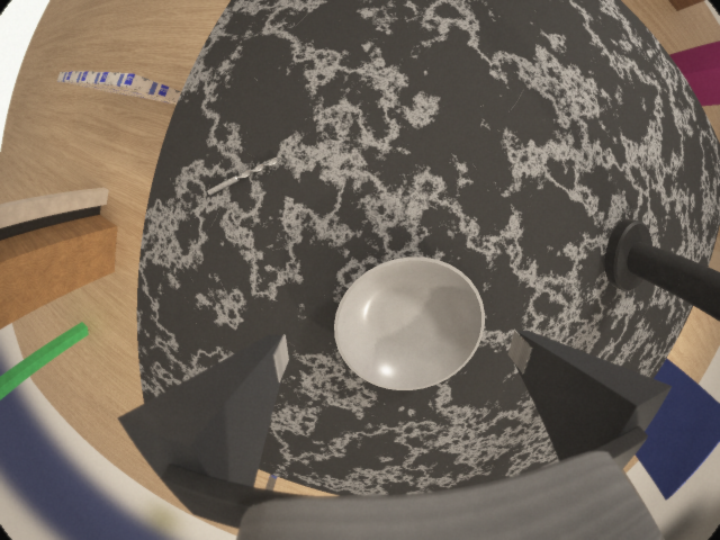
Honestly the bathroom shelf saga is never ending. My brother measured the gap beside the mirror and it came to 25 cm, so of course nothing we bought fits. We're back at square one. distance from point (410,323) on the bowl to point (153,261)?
Approx. 30.6 cm
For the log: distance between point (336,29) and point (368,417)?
Approx. 43.3 cm
